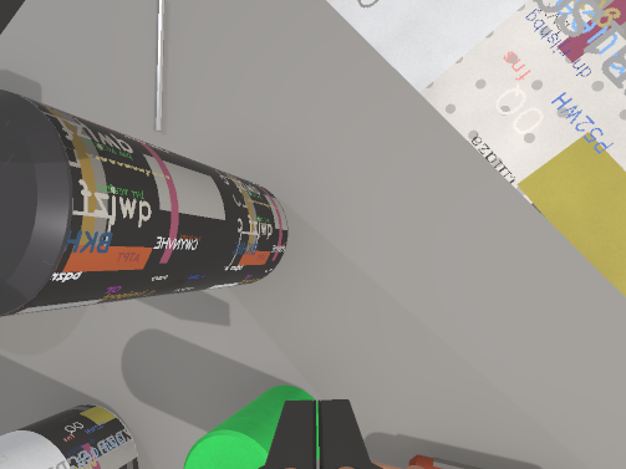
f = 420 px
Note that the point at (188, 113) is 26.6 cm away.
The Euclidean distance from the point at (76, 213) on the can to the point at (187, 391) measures 18.4 cm.
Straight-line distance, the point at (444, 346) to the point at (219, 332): 12.9 cm.
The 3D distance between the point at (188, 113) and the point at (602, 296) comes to 24.5 cm.
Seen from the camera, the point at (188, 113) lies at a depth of 26.6 cm.
